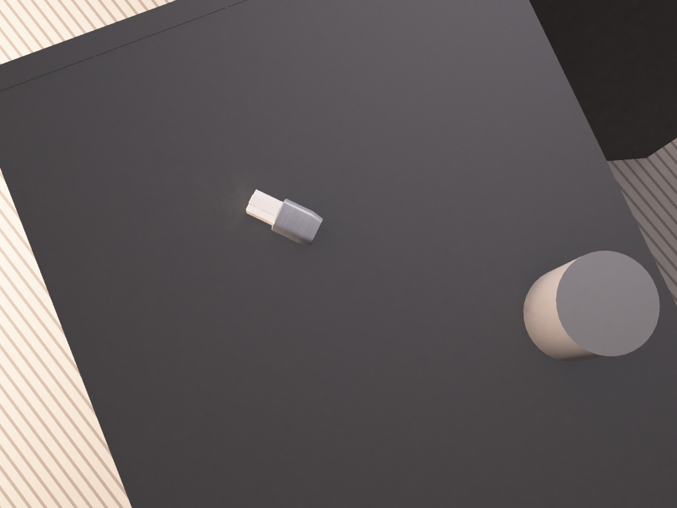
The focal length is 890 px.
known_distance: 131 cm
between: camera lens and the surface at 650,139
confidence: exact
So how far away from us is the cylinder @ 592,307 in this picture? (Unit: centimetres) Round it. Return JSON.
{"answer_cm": 50}
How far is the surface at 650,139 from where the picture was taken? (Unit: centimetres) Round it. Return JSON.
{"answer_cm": 131}
